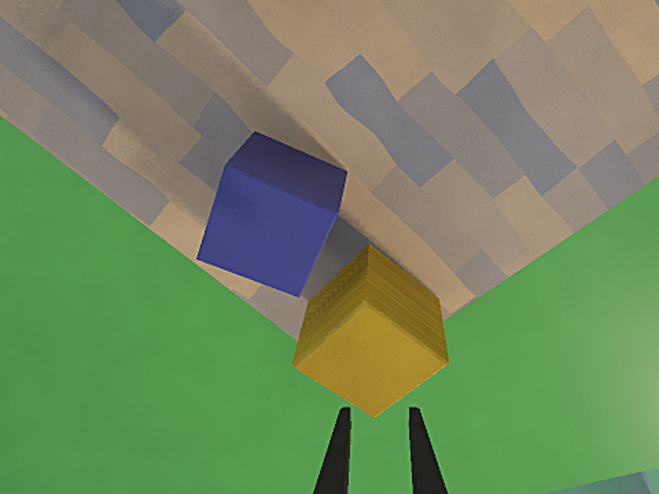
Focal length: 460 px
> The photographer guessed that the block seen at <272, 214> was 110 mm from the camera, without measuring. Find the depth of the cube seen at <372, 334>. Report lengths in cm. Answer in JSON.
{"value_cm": 16}
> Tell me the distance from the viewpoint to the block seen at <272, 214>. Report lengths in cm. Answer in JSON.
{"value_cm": 14.6}
